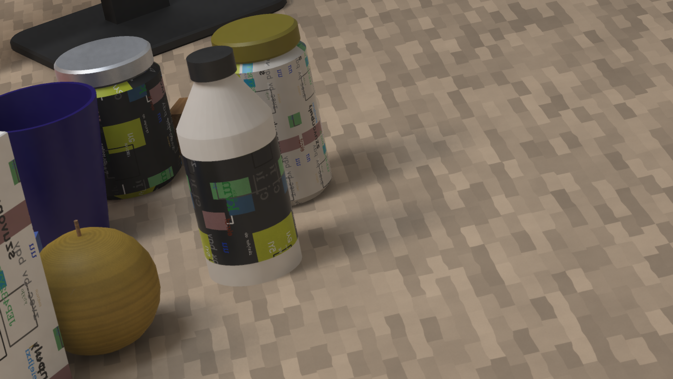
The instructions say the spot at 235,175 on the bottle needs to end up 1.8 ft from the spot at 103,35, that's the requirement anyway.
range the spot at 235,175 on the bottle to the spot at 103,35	1.9 ft
